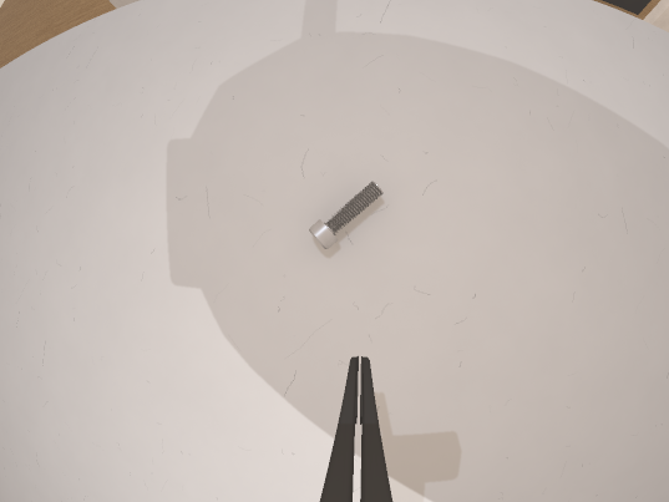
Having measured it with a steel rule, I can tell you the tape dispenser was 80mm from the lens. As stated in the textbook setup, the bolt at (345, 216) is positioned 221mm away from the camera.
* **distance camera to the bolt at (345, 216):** 221mm
